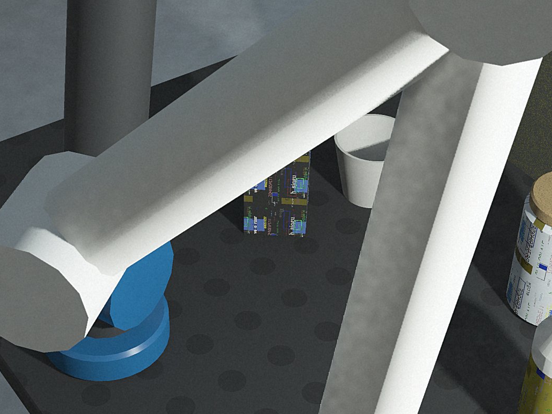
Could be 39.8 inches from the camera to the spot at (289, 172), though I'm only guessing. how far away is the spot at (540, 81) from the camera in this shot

Around 60.6 inches.

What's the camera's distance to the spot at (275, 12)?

Around 110.4 inches.

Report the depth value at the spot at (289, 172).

Around 48.7 inches.

